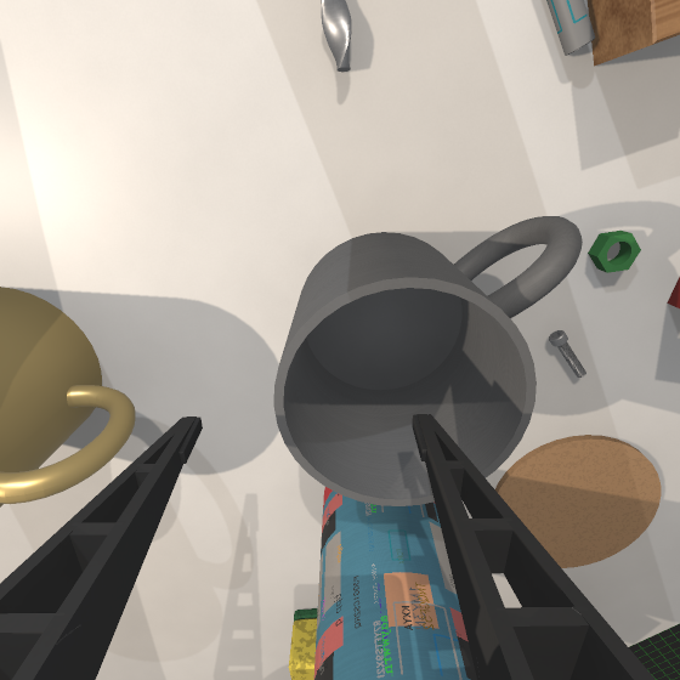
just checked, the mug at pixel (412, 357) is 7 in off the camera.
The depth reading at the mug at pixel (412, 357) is 7 in.
